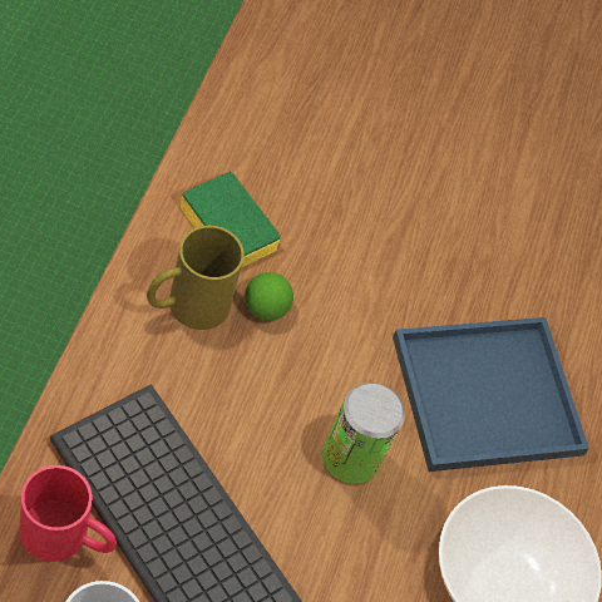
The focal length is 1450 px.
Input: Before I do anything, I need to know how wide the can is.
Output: around 6 cm
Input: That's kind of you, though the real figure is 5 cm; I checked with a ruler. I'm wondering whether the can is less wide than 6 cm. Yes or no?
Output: yes
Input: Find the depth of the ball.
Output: around 129 cm
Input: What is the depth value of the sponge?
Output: around 135 cm
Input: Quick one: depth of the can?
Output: around 117 cm
